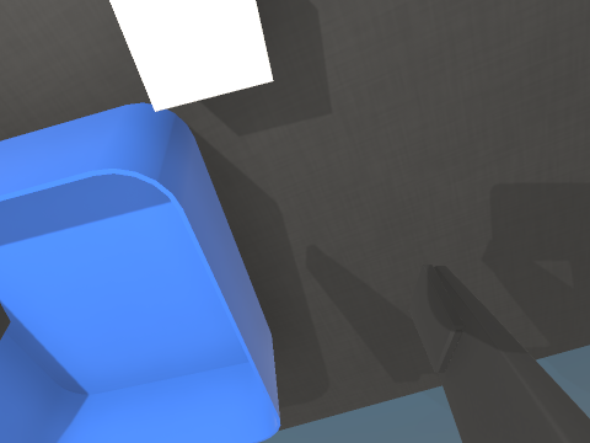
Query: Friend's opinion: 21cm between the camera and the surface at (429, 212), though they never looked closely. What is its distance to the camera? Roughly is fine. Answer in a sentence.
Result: The depth of the surface at (429, 212) is 26cm.
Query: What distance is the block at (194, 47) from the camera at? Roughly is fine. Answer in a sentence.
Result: The block at (194, 47) has a depth from the camera of 14cm.
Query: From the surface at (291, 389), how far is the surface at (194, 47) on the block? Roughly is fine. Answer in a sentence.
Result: Going straight from the surface at (194, 47) on the block to the surface at (291, 389) covers 30cm.
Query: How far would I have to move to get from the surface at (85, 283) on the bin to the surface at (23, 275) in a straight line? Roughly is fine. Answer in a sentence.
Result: From the surface at (85, 283) on the bin to the surface at (23, 275) it is 4cm.
